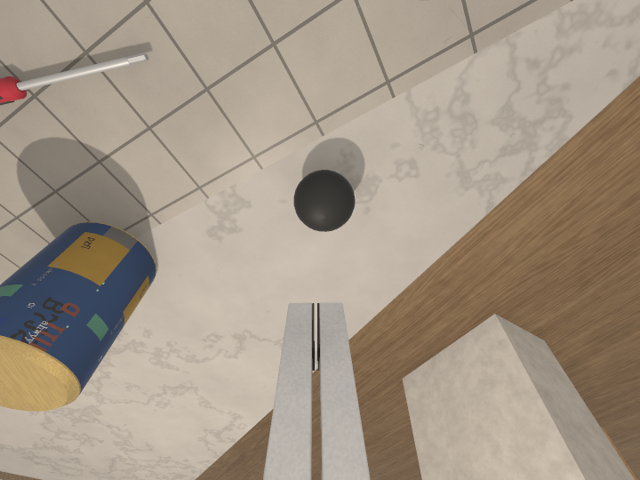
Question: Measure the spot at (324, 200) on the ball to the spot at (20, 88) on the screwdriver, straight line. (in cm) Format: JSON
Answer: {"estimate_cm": 18.5}

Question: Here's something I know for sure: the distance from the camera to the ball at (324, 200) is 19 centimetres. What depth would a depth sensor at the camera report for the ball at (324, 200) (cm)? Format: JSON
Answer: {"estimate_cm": 19}

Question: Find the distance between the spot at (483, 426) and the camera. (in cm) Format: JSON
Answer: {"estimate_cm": 133.4}

